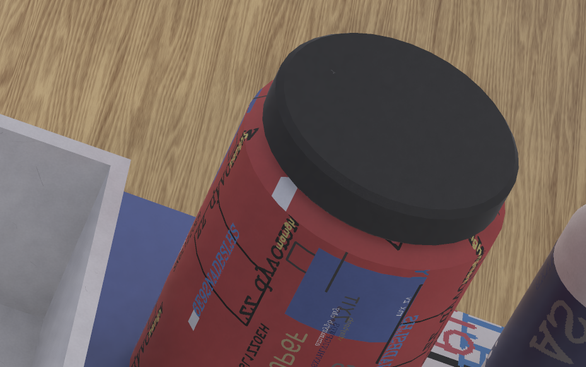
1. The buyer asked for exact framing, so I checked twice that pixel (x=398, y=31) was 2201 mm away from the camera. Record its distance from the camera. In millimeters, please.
2201 mm
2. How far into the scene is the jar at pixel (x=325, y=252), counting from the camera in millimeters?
approximately 778 mm
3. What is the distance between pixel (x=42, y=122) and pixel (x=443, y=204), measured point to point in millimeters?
approximately 1215 mm
